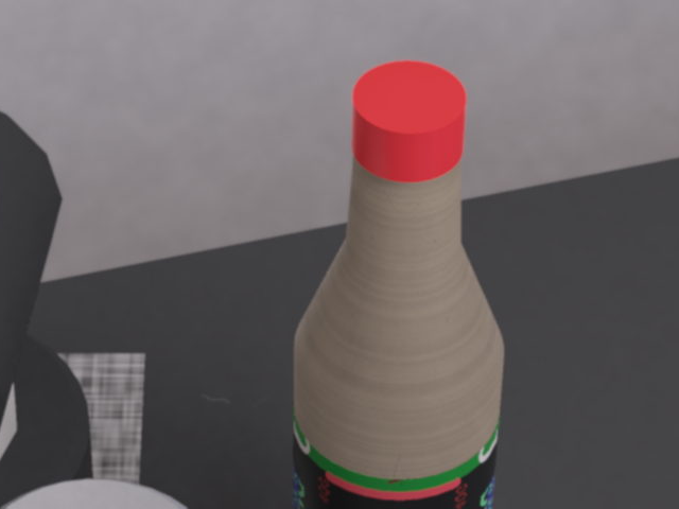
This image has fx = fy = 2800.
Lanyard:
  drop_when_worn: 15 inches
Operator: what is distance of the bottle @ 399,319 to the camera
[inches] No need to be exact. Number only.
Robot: 30
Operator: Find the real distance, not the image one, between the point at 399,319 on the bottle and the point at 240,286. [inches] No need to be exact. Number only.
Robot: 10
